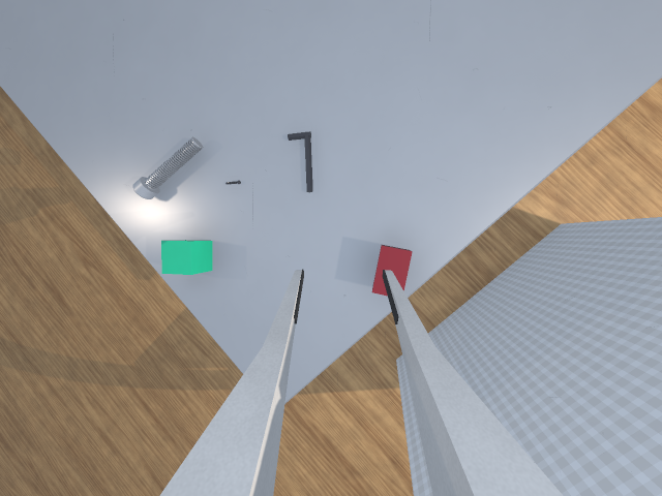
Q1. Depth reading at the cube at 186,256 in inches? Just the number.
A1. 11.5

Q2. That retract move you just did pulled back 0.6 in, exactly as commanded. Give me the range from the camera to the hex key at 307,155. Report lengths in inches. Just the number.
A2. 11.5

